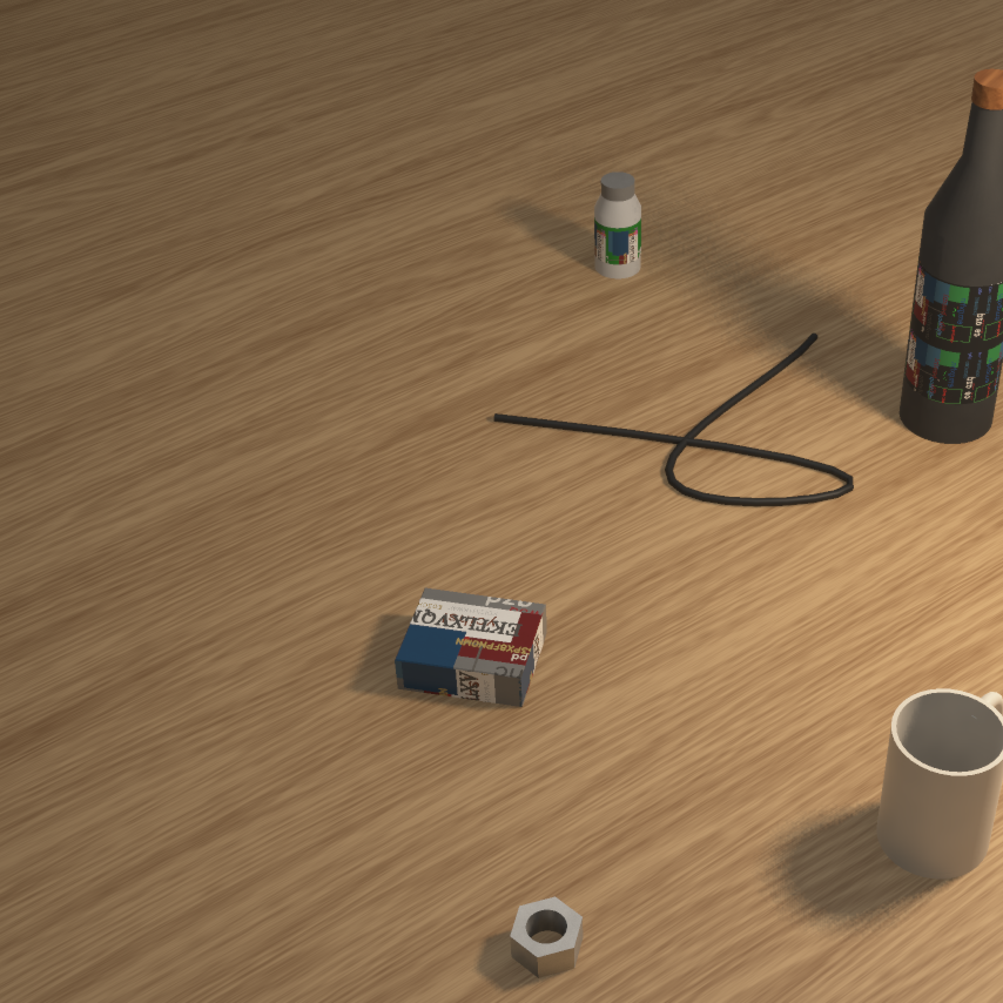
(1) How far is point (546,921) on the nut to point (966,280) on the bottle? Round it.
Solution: about 23 inches
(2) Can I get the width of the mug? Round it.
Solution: about 3 inches
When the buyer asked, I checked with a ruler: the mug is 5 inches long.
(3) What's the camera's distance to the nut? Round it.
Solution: about 46 inches
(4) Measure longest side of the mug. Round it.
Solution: 5 inches
